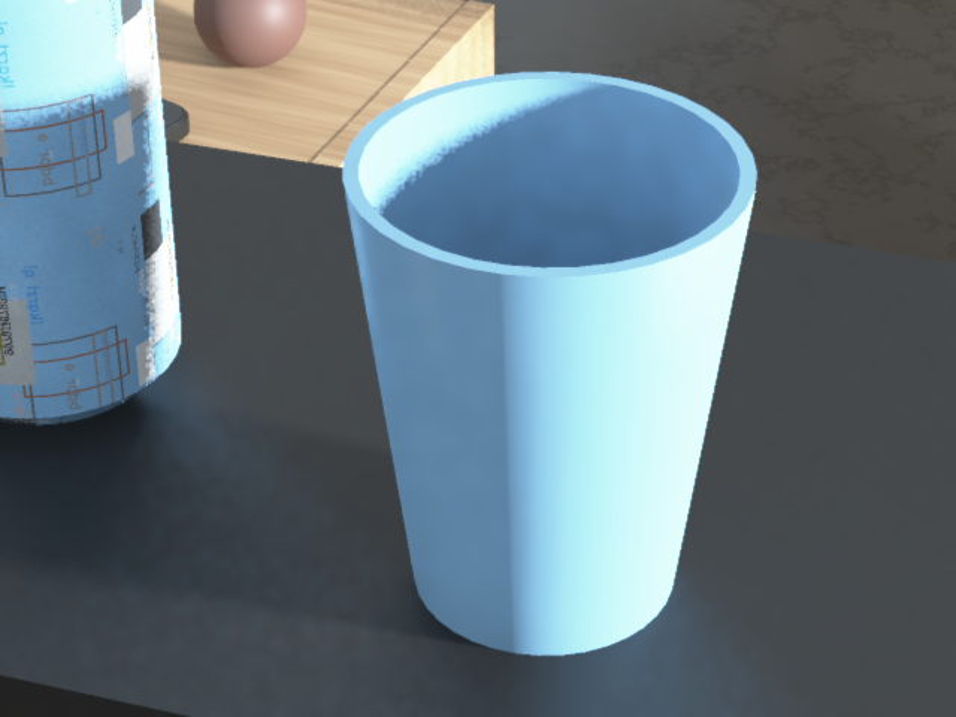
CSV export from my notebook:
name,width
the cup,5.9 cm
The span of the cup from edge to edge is 5.9 cm.
